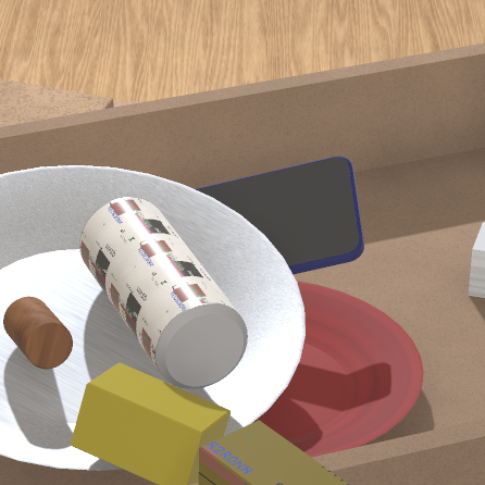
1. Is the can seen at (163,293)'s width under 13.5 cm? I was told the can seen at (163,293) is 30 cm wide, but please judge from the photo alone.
yes
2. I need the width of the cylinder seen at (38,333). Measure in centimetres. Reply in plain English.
That'd be about 2.6 cm.
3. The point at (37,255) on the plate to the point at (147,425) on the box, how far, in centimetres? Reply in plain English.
The distance is about 21.2 cm.
